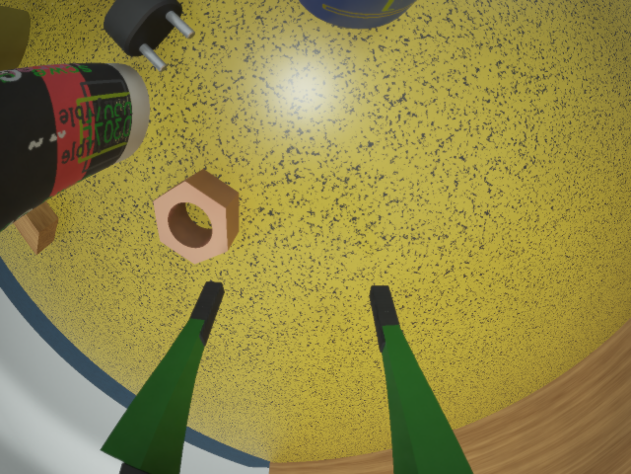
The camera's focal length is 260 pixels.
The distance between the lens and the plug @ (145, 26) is 0.067 m.
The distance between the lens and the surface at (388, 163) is 0.117 m.
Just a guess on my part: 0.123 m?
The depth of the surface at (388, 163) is 0.117 m.
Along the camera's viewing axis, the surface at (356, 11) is 0.063 m out.
